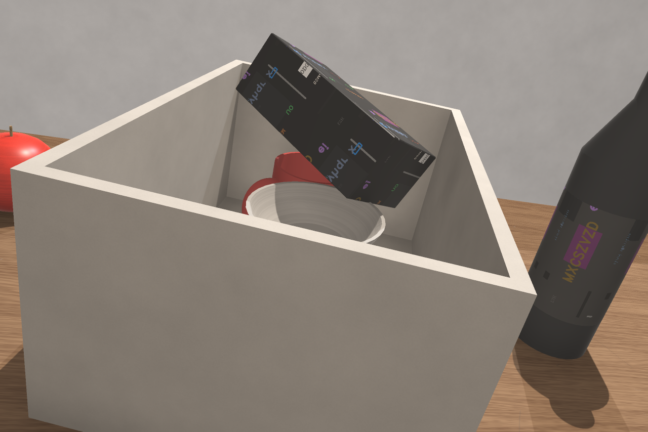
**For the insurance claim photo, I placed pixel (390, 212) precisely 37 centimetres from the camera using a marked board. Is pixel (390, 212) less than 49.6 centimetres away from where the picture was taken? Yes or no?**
yes

